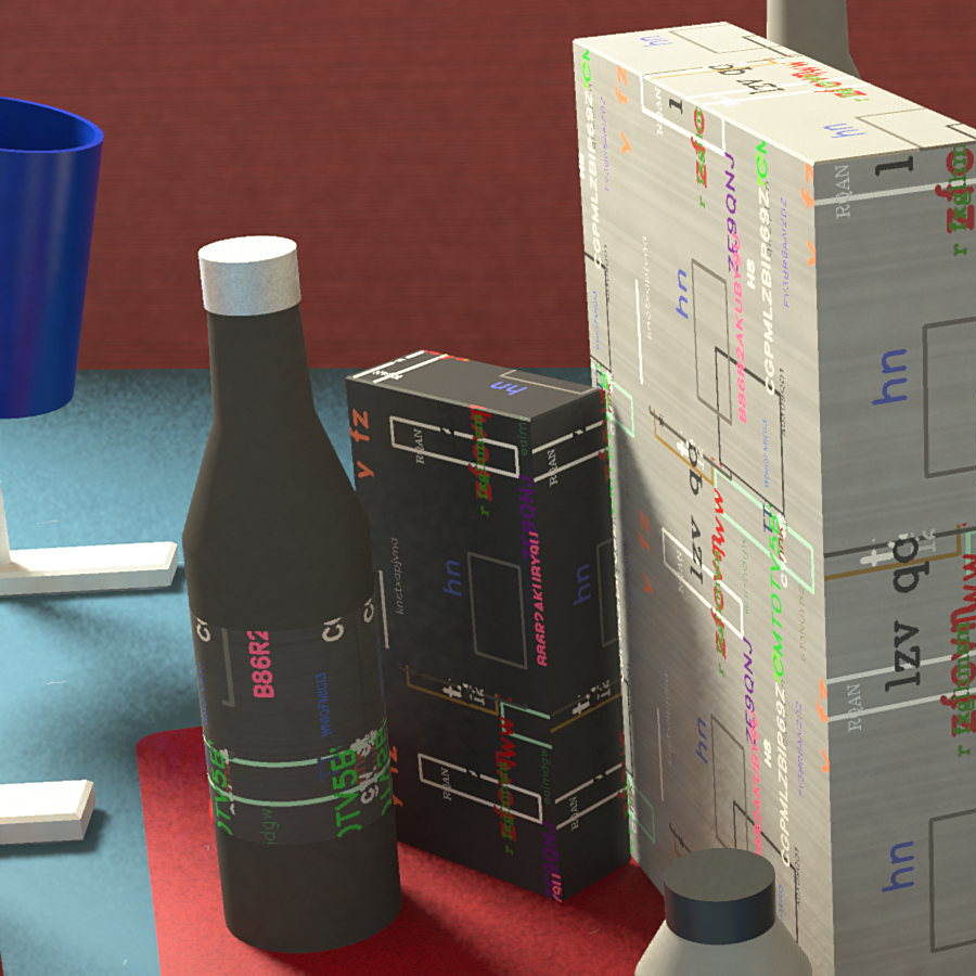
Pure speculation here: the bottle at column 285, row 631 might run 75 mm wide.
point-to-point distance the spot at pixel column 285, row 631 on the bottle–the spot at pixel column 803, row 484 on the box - 203 mm
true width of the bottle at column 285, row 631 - 59 mm
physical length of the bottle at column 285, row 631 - 235 mm
